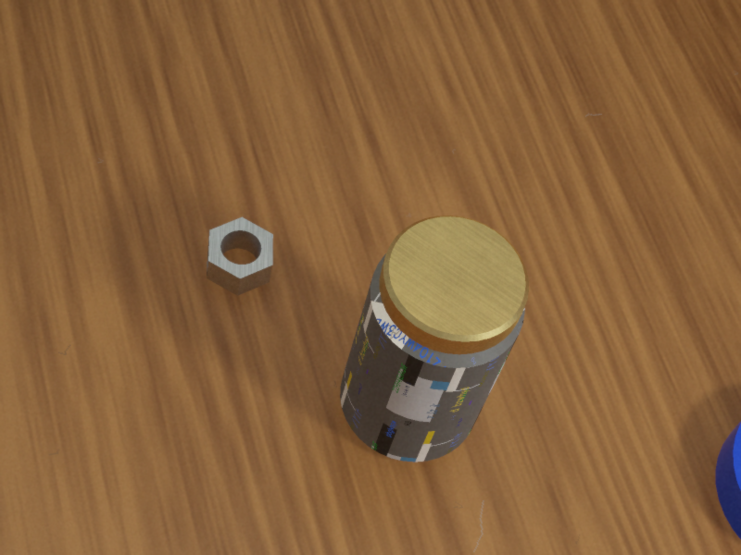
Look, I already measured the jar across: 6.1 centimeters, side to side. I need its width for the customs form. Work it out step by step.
Physical size ≈ 6.1 cm, as given
There's nothing to calculate: the width is 6.1 cm.
